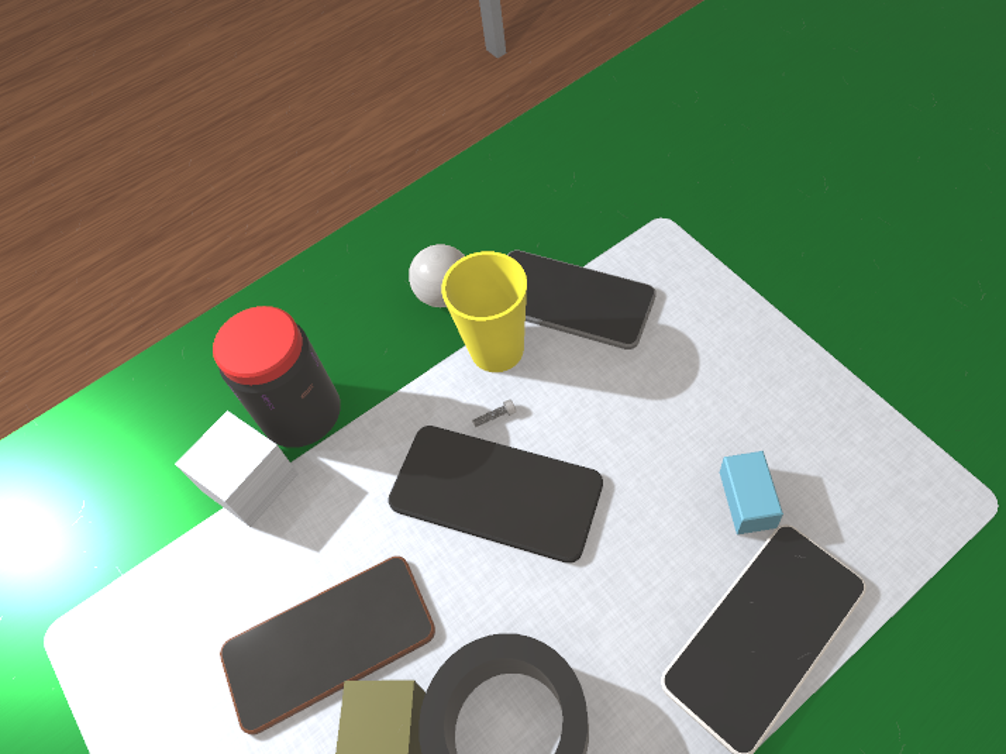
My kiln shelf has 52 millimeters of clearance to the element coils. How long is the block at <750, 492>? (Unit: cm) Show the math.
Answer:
Depth ≈ 63.9 cm
Opposite edges: (740, 454), (761, 530)
Span in the image = √((761 - 740)² + (530 - 454)²) = 79 px
Focal length ≈ 850 px
Real span = depth × span in the image / focal length = 63.9 × 79 / 850 = 5.9 cm
